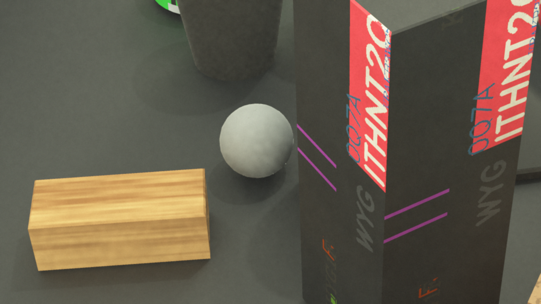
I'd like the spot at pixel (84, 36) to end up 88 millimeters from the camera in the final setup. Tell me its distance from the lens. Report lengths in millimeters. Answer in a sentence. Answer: It's roughly 782 mm from the lens.
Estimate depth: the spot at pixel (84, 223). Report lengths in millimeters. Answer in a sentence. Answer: I'd estimate 593 mm.
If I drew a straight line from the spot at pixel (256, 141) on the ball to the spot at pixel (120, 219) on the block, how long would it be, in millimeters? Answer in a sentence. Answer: It comes to 92 mm.
